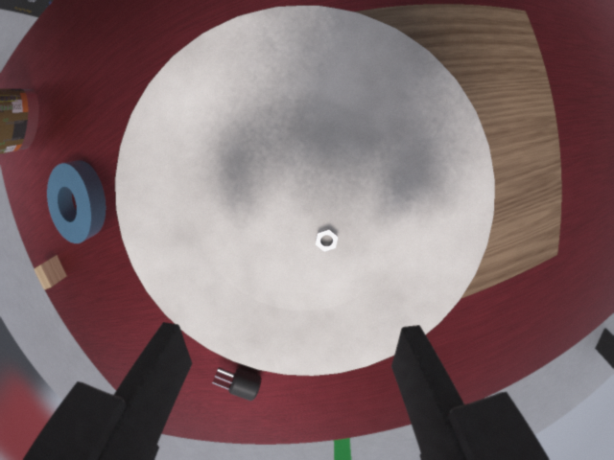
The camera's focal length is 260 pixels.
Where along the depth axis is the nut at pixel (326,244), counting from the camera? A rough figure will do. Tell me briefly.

Around 17 centimeters.

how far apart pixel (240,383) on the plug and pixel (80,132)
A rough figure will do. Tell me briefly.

Approximately 27 centimeters.

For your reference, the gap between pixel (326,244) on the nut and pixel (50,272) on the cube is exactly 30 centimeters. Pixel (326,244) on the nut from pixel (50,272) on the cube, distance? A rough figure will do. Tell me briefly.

Based on your figure, 30 centimeters.

